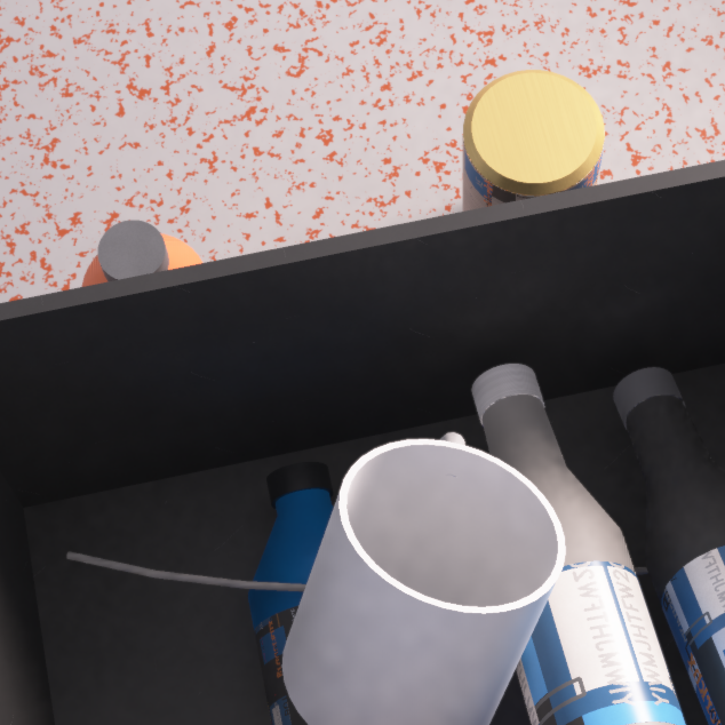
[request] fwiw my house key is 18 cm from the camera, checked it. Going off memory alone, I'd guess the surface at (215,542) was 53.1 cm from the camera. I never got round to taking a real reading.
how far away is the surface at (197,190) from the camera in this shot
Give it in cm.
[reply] approx. 107.5 cm
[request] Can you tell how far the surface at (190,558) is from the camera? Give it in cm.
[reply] approx. 99.6 cm
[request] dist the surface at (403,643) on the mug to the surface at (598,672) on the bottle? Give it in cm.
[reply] approx. 8.8 cm
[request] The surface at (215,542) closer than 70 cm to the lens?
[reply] no
